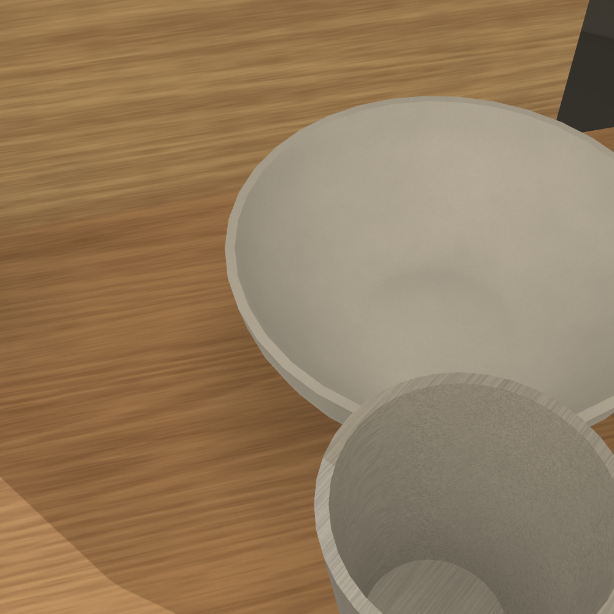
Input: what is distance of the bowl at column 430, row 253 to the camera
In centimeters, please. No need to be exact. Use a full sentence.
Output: The bowl at column 430, row 253 sits 32 cm from the camera.
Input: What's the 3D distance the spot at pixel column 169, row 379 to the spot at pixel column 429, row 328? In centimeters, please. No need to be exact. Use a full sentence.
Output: Taking depth into account, the spot at pixel column 169, row 379 and the spot at pixel column 429, row 328 are 9 cm apart.
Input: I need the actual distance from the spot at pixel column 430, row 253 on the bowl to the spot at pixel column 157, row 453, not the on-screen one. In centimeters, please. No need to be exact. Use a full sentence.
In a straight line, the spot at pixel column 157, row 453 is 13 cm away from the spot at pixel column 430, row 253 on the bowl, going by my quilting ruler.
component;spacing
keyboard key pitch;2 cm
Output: The direct distance between the spot at pixel column 430, row 253 on the bowl and the spot at pixel column 157, row 453 works out to 13 cm.
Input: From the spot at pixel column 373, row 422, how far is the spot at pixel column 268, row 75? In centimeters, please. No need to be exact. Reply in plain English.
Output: Straight-line distance, the spot at pixel column 373, row 422 to the spot at pixel column 268, row 75: 58 cm.
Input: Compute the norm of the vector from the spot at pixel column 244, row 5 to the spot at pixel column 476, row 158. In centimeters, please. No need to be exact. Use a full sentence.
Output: Measured in 3D, the distance from the spot at pixel column 244, row 5 to the spot at pixel column 476, row 158 is 41 cm.
